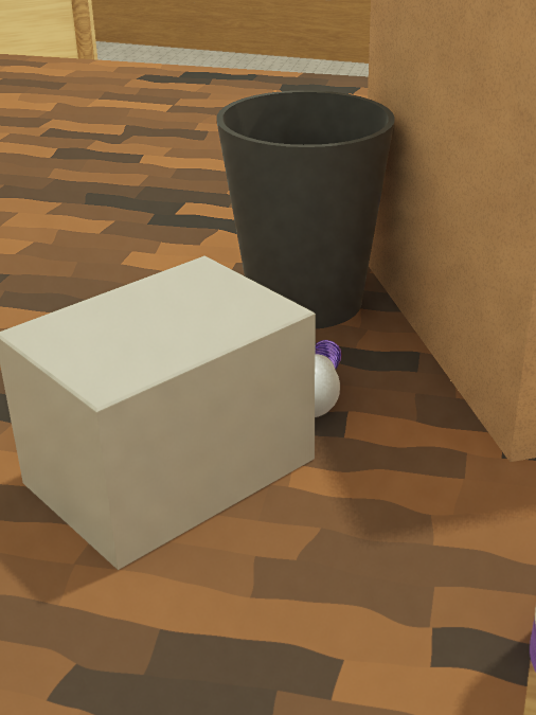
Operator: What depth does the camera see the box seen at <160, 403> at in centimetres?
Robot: 33.9 cm
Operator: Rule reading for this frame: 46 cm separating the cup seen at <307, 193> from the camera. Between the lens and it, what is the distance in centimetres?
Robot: 46 cm
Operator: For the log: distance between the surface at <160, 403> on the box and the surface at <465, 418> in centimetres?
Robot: 15.7 cm
